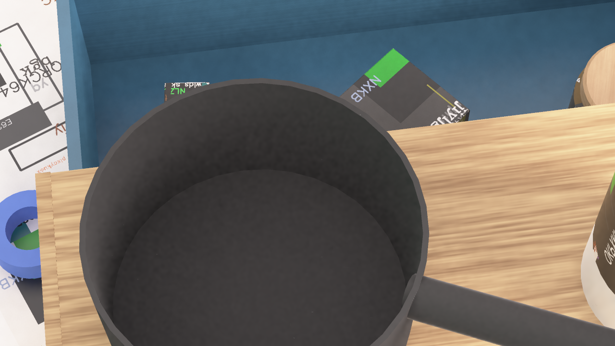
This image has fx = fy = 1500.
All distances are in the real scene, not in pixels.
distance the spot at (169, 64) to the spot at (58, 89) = 8.1 centimetres
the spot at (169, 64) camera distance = 106.5 centimetres
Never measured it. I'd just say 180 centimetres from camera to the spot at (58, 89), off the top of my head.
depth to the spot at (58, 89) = 107 centimetres
